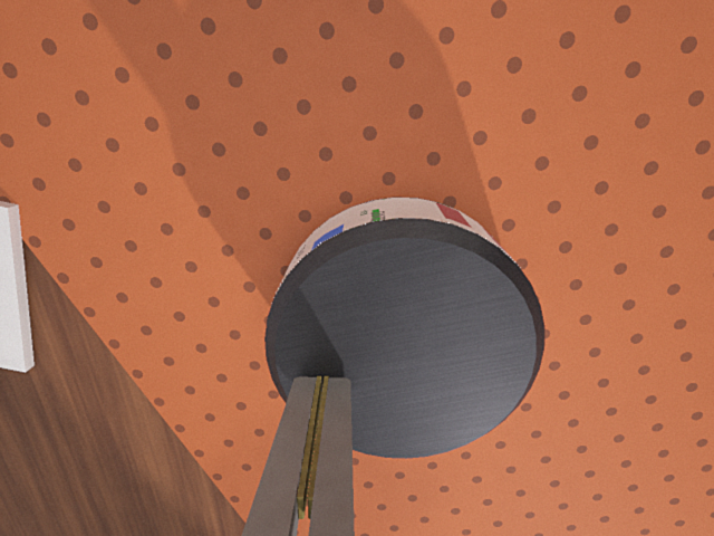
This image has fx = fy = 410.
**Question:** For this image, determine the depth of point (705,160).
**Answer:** 5.1 inches.

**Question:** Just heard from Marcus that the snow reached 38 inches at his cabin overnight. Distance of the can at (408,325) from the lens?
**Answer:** 4.6 inches.

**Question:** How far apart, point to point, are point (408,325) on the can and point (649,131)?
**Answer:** 3.8 inches.

